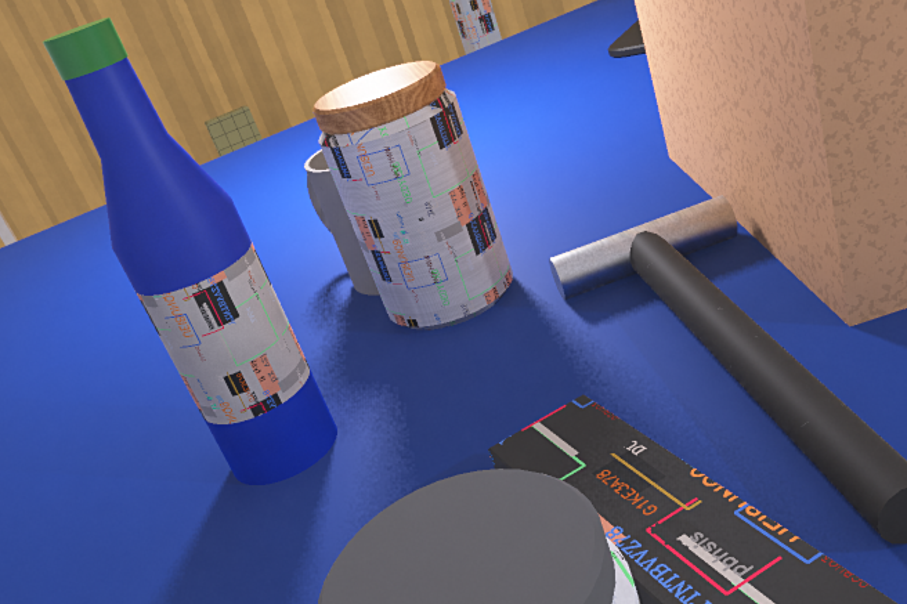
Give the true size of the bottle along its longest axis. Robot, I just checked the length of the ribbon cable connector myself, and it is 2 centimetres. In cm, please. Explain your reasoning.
Distance ≈ 44.2 cm
Edge pixels: (81, 26), (289, 476)
Size in the image = √((289 − 81)² + (476 − 26)²) = 496 px
Focal length ≈ 950 px
Actual size = distance × size in the image / focal length = 44.2 × 496 / 950 = 23.1 cm
